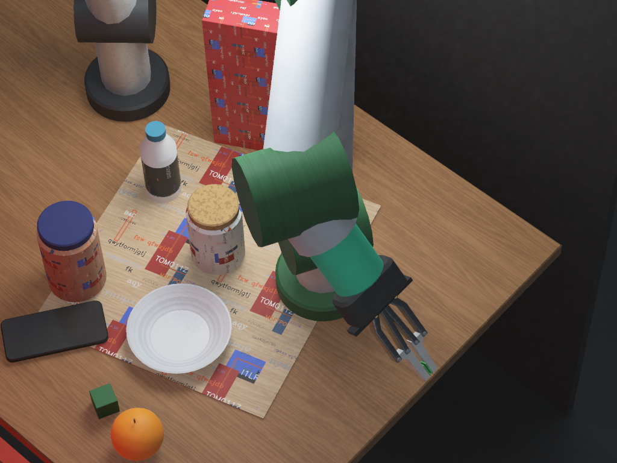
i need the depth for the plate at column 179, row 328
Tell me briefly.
Looks like 2.65 m.
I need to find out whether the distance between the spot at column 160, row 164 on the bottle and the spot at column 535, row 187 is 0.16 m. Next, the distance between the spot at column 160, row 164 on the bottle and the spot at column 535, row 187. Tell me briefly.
0.62 m
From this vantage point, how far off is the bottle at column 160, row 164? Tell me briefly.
The depth is 2.7 m.
